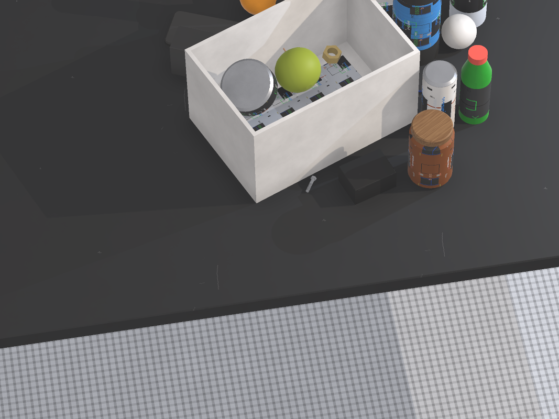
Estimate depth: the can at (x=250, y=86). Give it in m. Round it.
The can at (x=250, y=86) sits about 4.1 m away.
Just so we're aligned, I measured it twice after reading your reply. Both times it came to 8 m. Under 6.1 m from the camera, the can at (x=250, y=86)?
No
